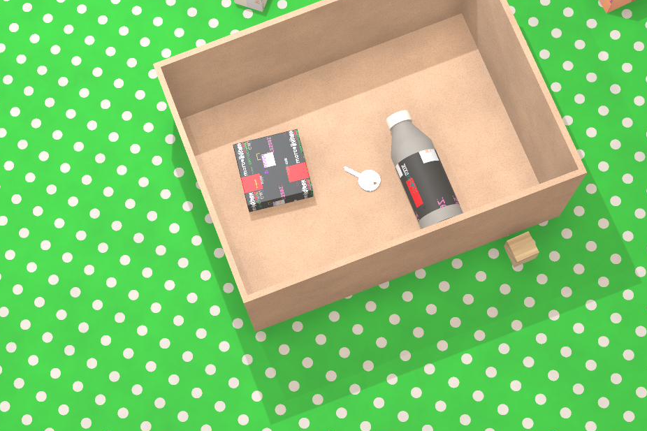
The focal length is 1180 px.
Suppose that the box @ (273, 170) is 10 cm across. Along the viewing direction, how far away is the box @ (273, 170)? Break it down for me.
Actual span = 10.0 cm (given)
Opposite edges: (241, 178), (305, 162)
Apparent span = sqrt((305 - 241)**2 + (178 - 162)**2) = 66 px
Distance from the camera = focal length * actual span / apparent span = 1180 * 10.0 / 66 = 178.8 cm
